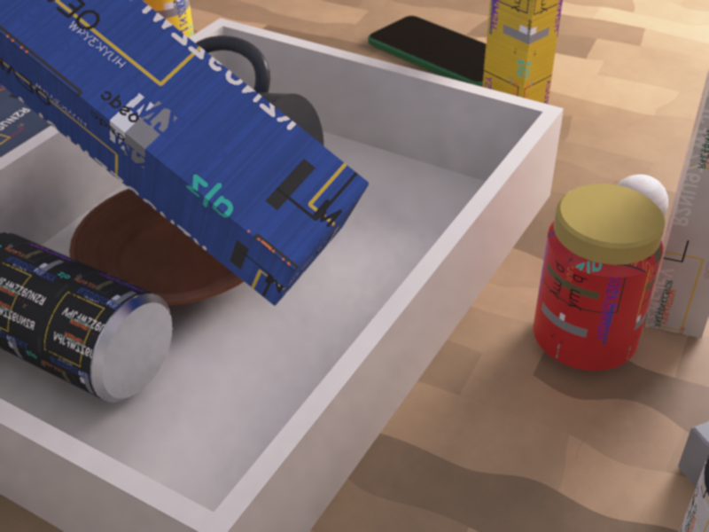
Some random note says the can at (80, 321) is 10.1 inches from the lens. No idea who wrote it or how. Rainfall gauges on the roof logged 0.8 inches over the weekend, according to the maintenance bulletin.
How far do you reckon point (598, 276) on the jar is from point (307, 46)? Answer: 13 inches.
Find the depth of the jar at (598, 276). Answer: 19.4 inches.
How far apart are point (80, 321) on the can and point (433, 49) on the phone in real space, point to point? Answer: 19 inches.
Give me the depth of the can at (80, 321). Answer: 19.4 inches.
